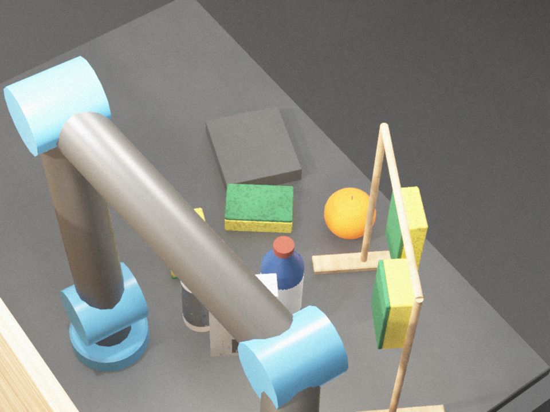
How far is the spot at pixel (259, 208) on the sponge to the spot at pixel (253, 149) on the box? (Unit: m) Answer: 0.13 metres
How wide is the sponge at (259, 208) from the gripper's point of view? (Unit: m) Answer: 0.11 metres
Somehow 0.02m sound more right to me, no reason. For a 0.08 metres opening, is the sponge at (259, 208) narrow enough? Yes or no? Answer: no
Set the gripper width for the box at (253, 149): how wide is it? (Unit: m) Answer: 0.13 metres
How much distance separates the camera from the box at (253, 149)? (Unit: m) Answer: 1.96 metres
